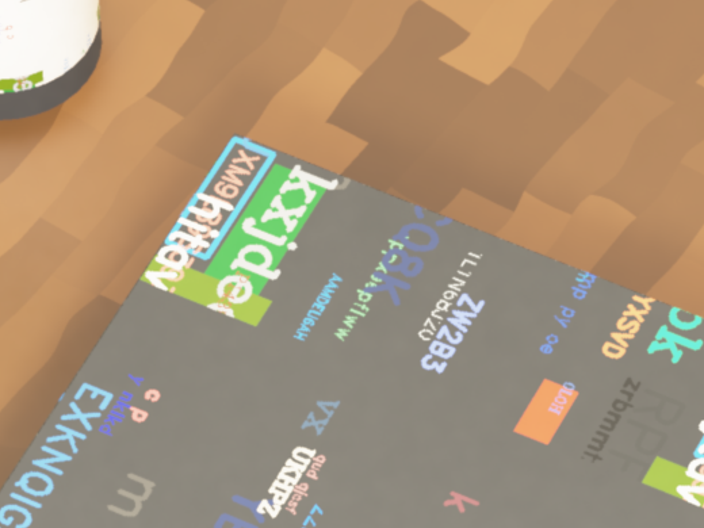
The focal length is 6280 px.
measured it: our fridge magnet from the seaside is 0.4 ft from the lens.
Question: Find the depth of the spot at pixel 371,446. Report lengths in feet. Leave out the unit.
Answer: 6.5

